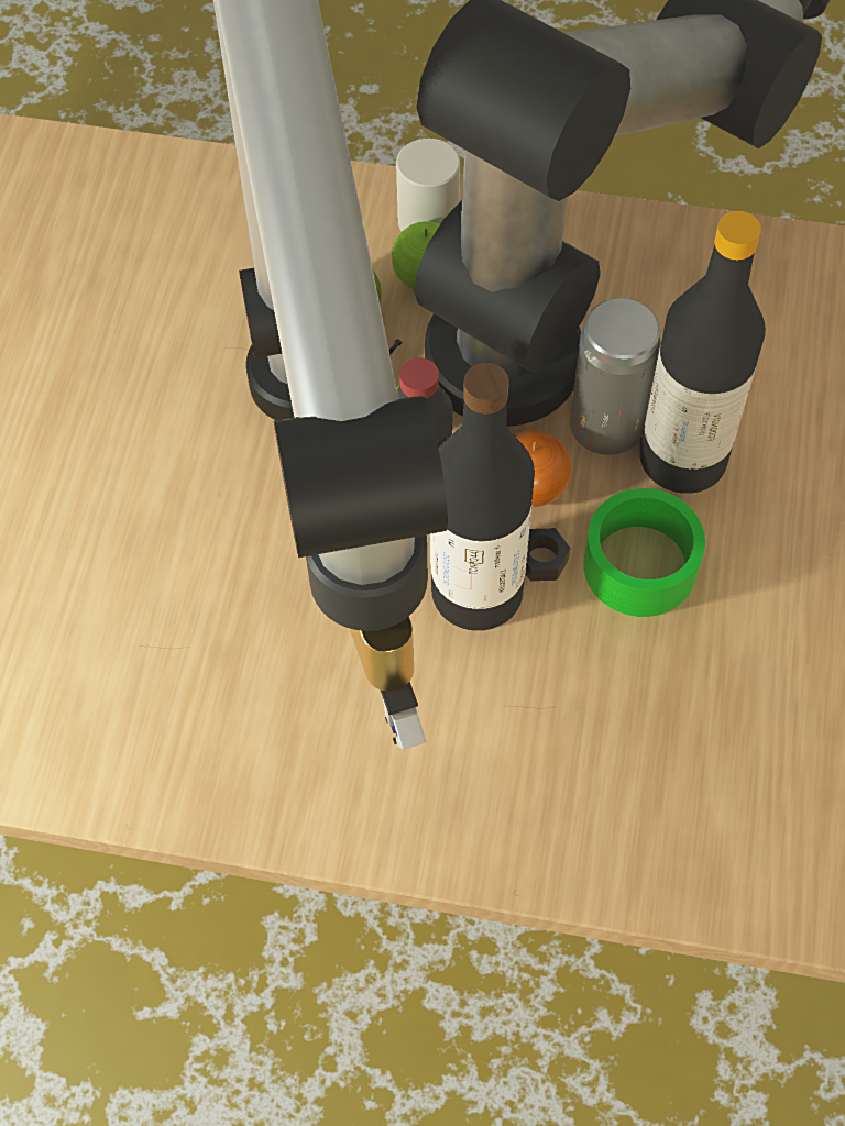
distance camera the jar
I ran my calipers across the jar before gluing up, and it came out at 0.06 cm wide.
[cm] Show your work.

0.06 cm can't be right, so I'll go by the picture.
Actual size ≈ 6.2 cm
Endpoints: (576, 371), (652, 381)
Apparent size = sqrt((652 - 576)^2 + (381 - 371)^2) = 77 px
Focal length ≈ 1650 px
Distance from the camera = focal length * actual size / apparent size = 1650 * 6.2 / 77 = 132.9 cm
